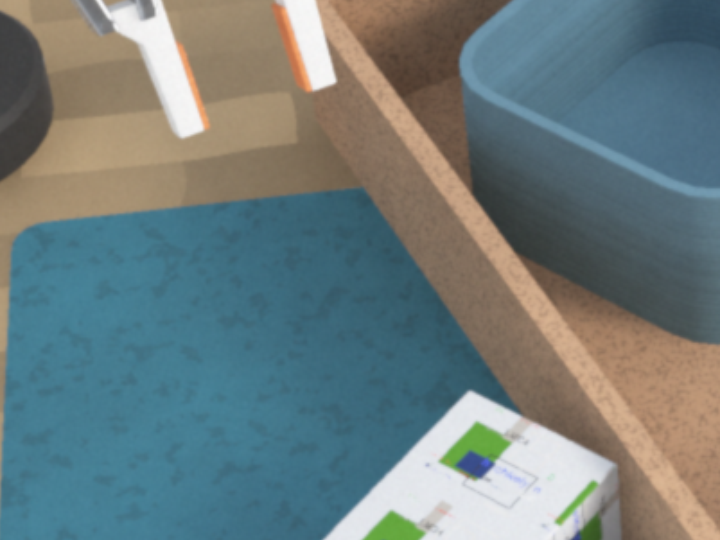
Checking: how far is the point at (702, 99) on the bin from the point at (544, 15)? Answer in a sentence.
A string stretched from the point at (702, 99) on the bin to the point at (544, 15) would measure 9.7 cm.
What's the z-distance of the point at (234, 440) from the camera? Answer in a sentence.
The point at (234, 440) has a depth from the camera of 123.1 cm.
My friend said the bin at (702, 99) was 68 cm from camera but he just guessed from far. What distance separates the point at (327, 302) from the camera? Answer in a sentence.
Relative to the camera, the point at (327, 302) sits at a depth of 128.5 cm.
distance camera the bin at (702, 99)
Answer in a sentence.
The distance from the camera to the bin at (702, 99) is 134.6 cm.
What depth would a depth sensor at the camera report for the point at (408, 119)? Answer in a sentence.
Relative to the camera, the point at (408, 119) sits at a depth of 125.3 cm.
